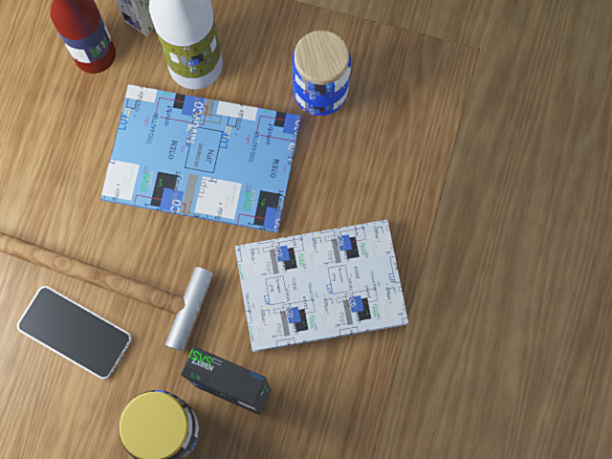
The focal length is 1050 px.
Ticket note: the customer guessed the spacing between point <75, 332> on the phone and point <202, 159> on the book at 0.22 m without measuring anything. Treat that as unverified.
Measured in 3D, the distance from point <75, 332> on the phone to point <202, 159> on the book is 0.29 m.
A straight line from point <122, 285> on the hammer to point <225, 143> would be 0.24 m long.
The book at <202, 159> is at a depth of 1.43 m.
